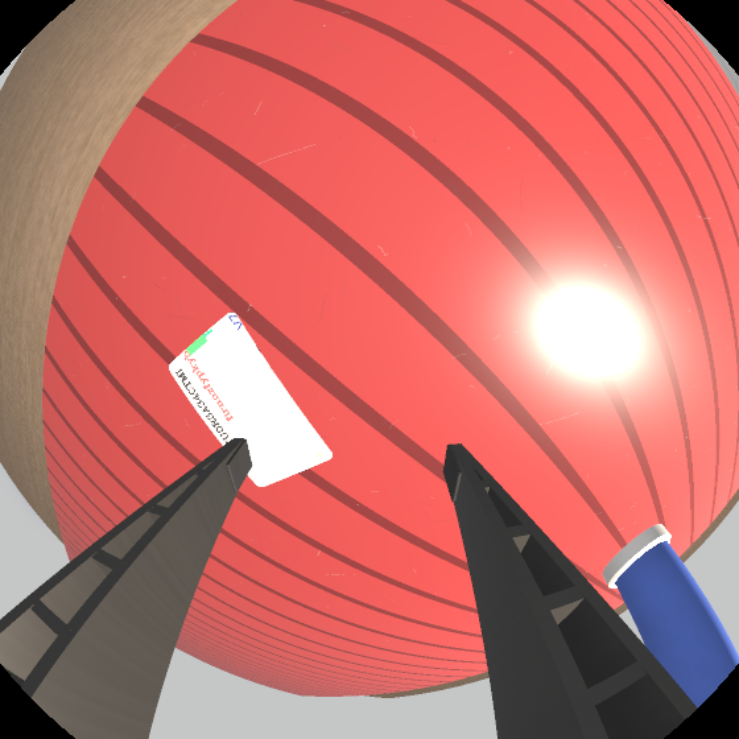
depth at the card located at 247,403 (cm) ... 13
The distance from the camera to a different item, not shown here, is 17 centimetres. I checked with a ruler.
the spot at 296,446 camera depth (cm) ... 14
